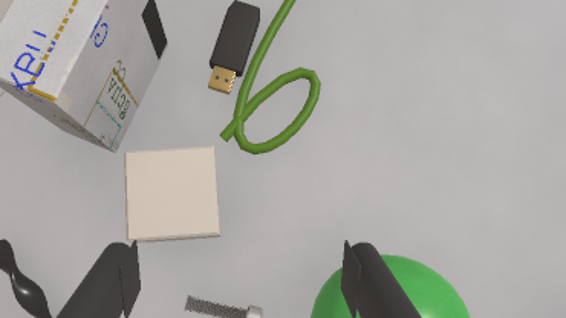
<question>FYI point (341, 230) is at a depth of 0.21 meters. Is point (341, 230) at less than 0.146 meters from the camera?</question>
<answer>Nope.</answer>
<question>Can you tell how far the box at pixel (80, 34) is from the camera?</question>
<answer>Depth: 0.136 meters.</answer>
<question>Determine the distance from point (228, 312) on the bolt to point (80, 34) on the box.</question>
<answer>0.134 meters</answer>
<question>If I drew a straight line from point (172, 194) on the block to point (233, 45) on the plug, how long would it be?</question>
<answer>0.092 meters</answer>
